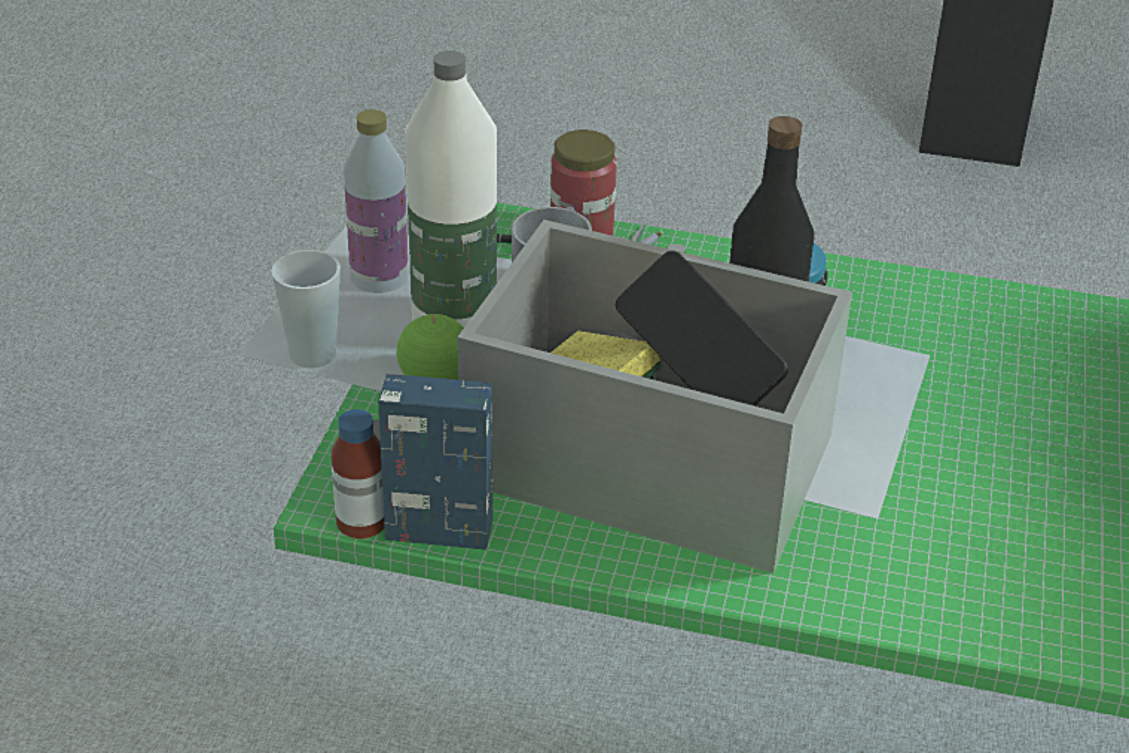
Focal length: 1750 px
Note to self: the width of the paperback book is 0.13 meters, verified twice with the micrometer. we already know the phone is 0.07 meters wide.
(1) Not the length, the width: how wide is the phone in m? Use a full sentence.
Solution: Width-wise, the phone comes in at 0.07 meters.
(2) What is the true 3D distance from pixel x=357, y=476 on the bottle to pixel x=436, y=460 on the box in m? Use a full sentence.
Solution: Between pixel x=357, y=476 on the bottle and pixel x=436, y=460 on the box, the distance is 0.07 meters.
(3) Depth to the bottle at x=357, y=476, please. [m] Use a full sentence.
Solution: In camera coordinates, the bottle at x=357, y=476 has a depth of 1.44 meters.
